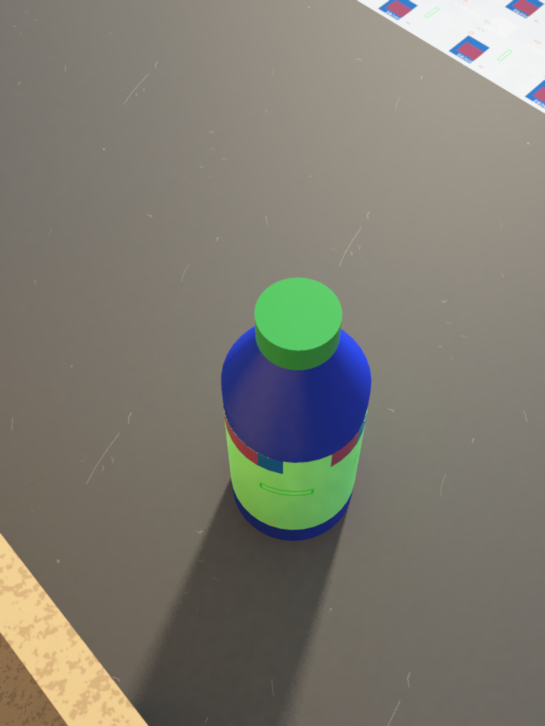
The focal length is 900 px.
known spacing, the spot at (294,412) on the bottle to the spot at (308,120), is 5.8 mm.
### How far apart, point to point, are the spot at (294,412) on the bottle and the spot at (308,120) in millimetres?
That 5.8 mm doesn't fit this picture. I'd estimate 288 mm.

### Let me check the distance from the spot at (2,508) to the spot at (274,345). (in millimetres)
195 mm

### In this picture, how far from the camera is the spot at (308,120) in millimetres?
Depth: 558 mm.

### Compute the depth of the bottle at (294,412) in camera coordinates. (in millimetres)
Looks like 324 mm.

